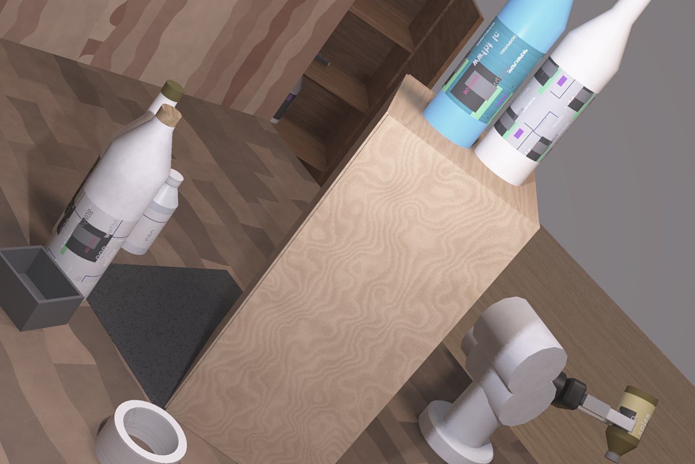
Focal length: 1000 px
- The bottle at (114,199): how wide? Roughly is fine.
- 9 centimeters
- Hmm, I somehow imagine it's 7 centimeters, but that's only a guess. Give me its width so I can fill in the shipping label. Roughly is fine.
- Approximately 9 centimeters.
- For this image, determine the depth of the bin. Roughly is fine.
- Estimated at 137 centimeters.
